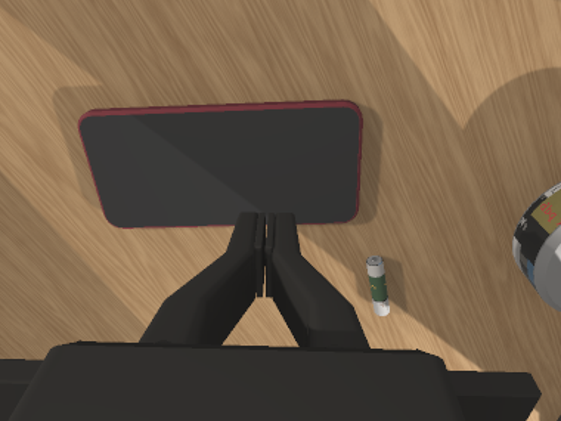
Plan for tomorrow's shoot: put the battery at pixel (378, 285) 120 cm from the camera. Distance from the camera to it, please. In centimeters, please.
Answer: Around 26.6 cm
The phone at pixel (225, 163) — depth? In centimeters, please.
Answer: Around 22.8 cm
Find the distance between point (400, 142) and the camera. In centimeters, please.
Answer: Around 22.7 cm
